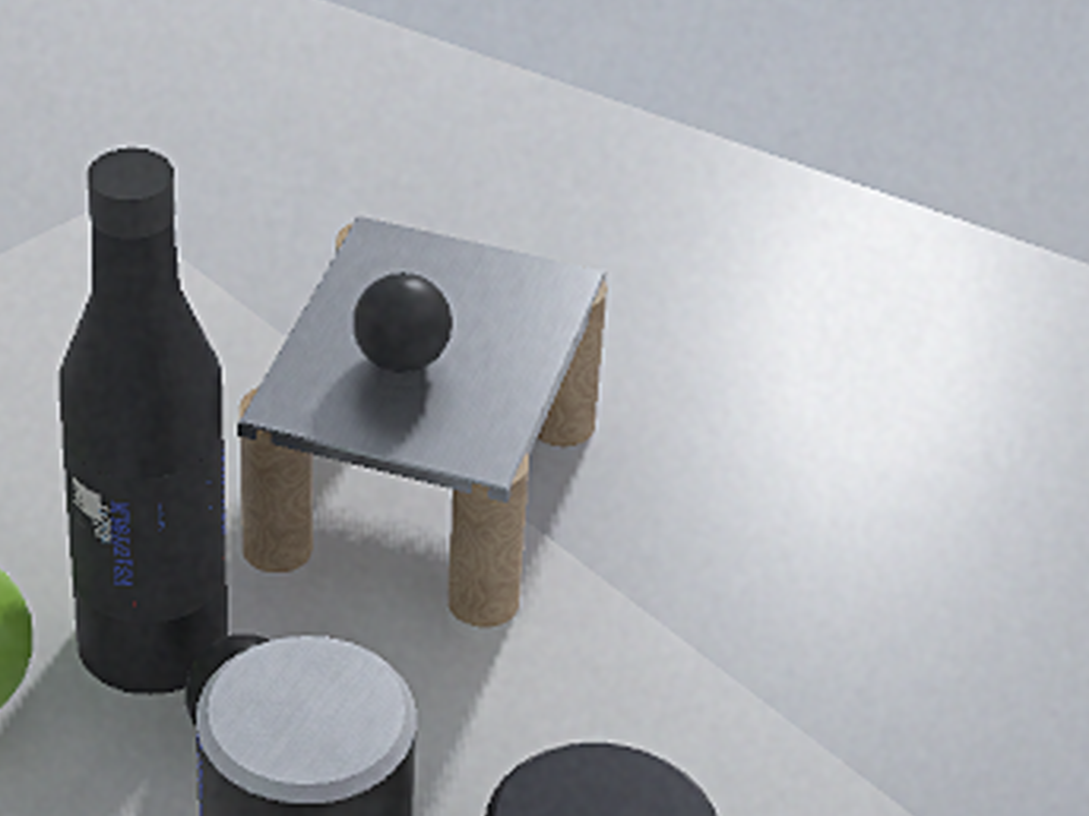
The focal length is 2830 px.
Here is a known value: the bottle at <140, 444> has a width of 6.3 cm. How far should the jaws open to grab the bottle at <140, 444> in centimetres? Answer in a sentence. The width of the bottle at <140, 444> is 6.3 cm.
